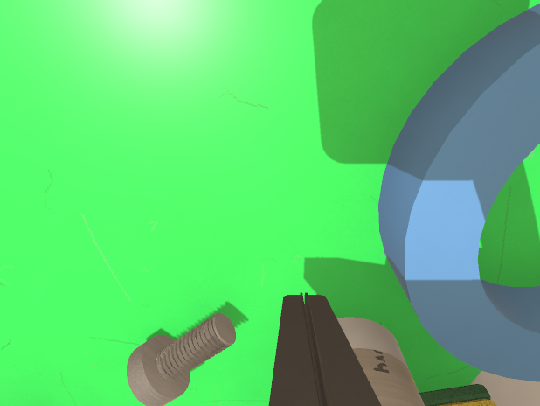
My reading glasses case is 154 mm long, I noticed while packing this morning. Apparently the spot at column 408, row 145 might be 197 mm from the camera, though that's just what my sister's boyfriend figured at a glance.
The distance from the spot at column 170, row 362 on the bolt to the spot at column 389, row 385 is 72 mm.
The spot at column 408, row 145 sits 97 mm from the camera.
